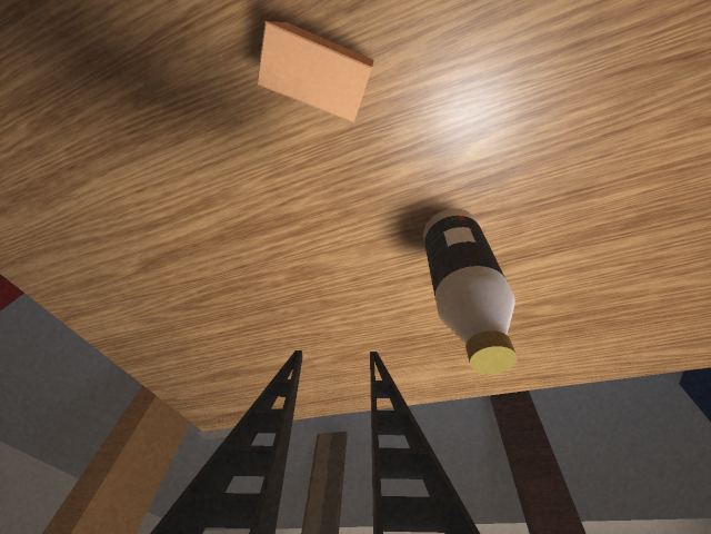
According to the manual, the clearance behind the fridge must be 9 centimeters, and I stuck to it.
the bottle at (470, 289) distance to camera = 23 centimeters.
